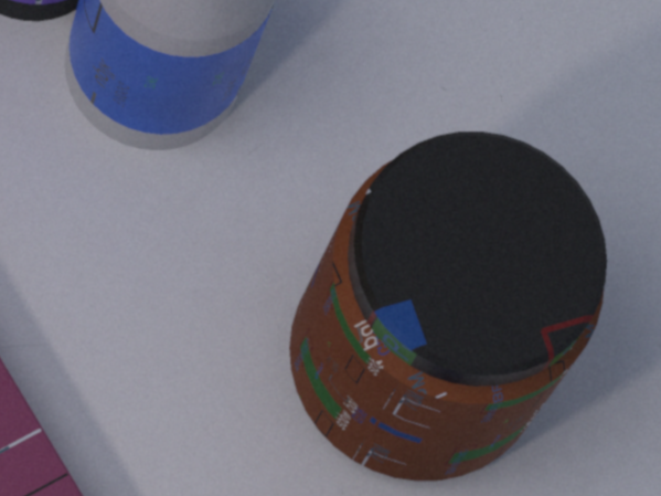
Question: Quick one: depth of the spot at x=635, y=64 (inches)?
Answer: 53.4 inches

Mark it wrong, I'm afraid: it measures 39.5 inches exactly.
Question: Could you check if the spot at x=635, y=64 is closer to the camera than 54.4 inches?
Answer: yes

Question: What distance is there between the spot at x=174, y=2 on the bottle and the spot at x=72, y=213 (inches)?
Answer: 3.3 inches

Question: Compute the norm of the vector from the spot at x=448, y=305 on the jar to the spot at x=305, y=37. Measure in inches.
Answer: 5 inches

